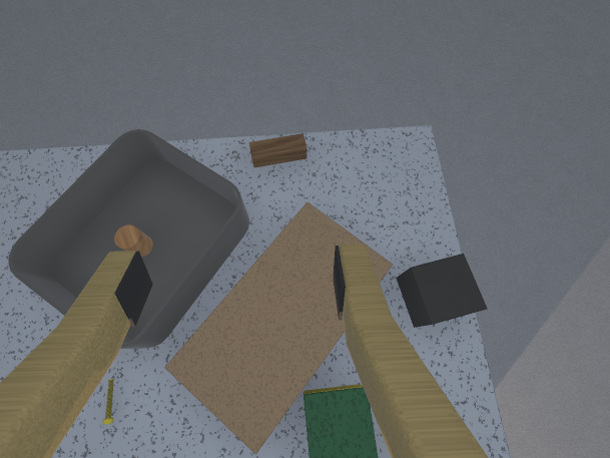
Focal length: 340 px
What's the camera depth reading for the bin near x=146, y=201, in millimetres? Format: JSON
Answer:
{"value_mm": 419}
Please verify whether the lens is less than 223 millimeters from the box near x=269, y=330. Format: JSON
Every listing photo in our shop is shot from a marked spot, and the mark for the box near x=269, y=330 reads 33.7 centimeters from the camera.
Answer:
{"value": false}
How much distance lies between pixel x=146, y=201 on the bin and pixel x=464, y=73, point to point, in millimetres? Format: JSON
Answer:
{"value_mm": 1496}
